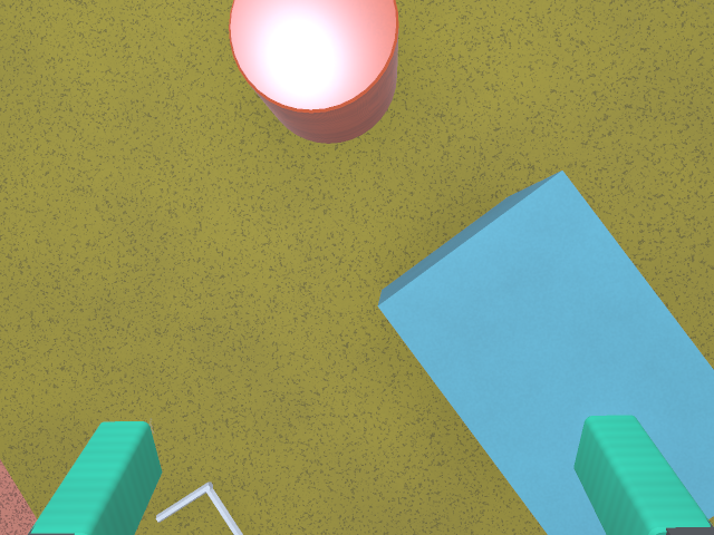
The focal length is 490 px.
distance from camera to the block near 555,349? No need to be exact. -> 13cm
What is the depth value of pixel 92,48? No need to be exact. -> 20cm
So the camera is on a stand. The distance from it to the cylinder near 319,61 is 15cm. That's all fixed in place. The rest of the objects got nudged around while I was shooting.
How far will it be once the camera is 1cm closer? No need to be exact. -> 14cm
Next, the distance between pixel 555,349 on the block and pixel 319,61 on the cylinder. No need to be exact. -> 11cm
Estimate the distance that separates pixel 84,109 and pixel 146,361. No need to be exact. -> 11cm
